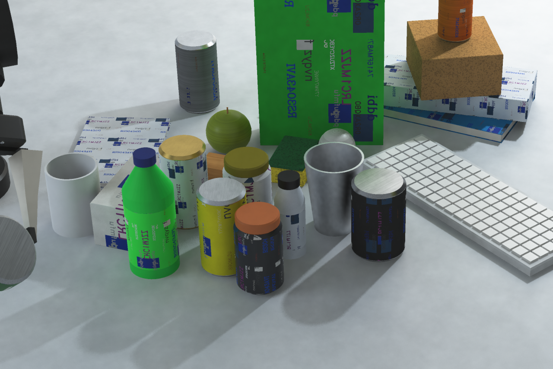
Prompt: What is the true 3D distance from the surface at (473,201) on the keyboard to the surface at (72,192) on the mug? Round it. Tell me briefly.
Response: Just about 0.6 m.

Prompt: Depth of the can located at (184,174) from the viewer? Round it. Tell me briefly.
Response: Roughly 1.9 m.

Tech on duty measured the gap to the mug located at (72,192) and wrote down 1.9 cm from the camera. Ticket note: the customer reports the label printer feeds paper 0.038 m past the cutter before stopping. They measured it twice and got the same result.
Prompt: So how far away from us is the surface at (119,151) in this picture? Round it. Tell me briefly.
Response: About 2.1 m.

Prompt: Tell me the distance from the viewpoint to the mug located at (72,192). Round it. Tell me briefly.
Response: That 1.9 cm doesn't fit this picture. I'd estimate 1.9 m.

